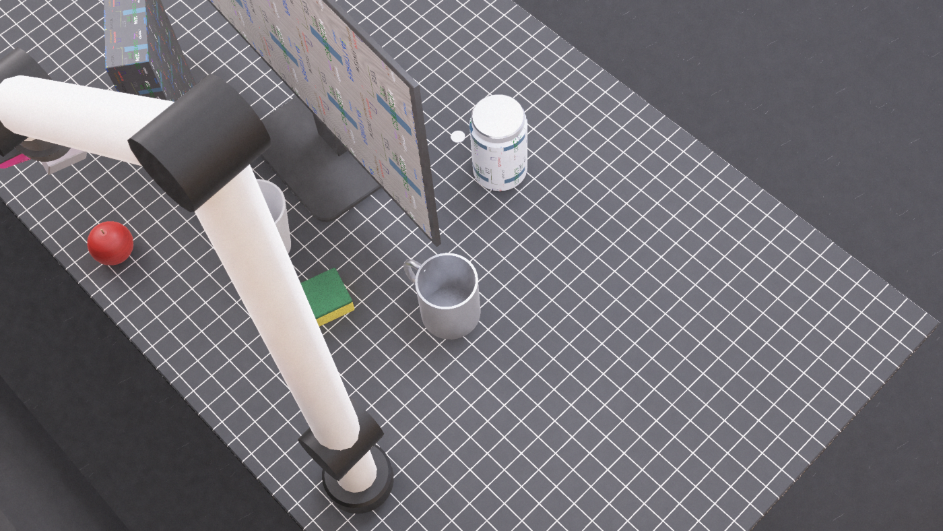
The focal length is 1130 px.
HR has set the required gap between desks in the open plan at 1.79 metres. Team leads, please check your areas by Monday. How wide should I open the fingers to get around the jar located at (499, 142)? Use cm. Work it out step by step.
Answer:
Distance from the camera ~ 160.7 cm
Edges: (471, 142), (527, 142)
Size in the image = 527 - 471 = 56 px
True size = distance from the camera * size in the image / focal length = 160.7 * 56 / 1130 = 8.0 cm
